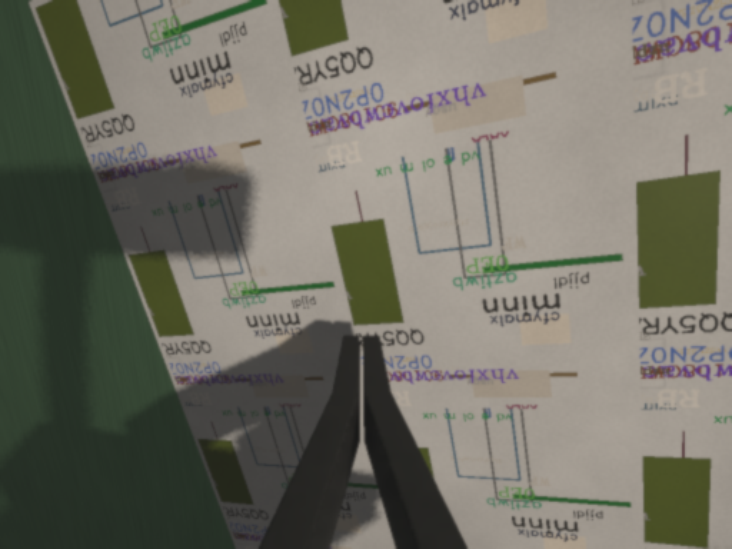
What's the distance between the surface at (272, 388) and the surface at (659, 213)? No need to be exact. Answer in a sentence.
The distance from the surface at (272, 388) to the surface at (659, 213) is 12 centimetres.
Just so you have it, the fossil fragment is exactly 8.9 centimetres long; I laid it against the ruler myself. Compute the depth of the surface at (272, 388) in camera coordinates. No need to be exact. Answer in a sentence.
The distance between the lens and the surface at (272, 388) is 15 centimetres.
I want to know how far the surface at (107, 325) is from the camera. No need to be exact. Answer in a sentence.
The depth of the surface at (107, 325) is 17 centimetres.
